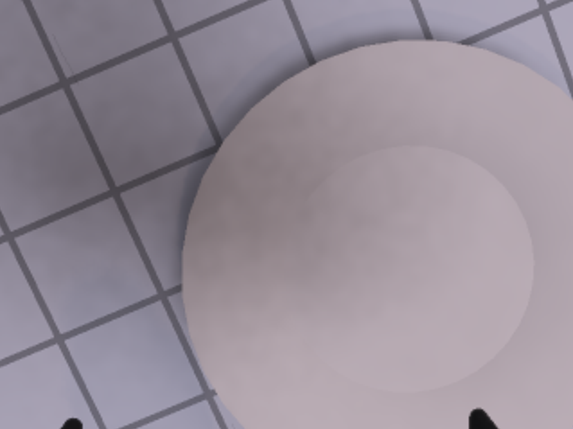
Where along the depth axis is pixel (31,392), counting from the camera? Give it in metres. 0.28 m
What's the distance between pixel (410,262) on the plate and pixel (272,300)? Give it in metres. 0.05 m
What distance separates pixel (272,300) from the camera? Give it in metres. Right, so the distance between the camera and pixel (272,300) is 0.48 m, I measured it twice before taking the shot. 0.48 m
